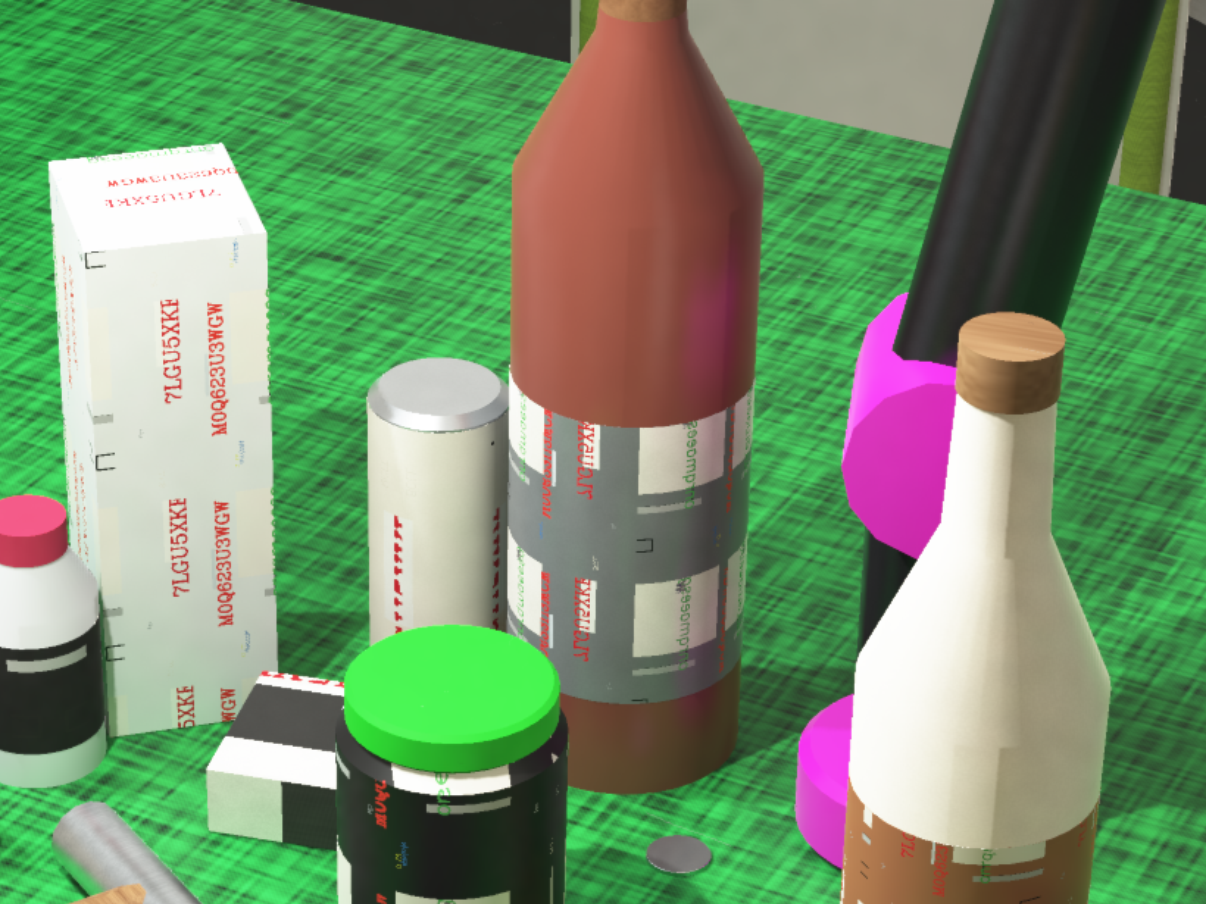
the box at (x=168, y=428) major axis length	0.7 ft
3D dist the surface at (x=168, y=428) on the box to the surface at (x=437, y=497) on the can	0.3 ft
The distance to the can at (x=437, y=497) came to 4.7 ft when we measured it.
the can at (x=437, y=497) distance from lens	4.7 ft
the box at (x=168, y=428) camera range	4.7 ft
